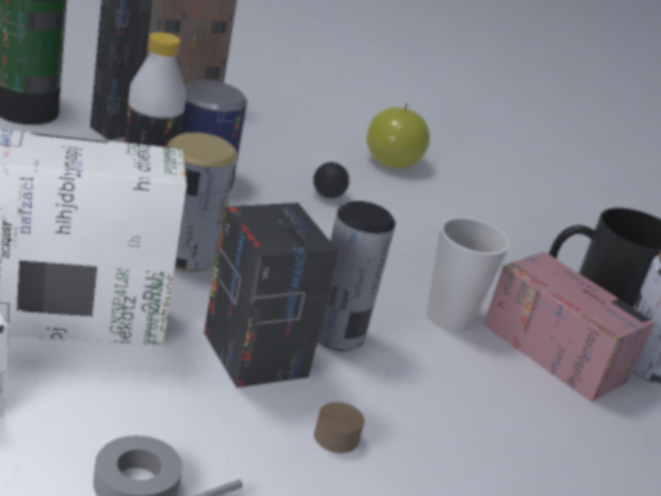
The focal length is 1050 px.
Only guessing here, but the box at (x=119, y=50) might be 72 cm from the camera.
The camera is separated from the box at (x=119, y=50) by 118.3 cm.
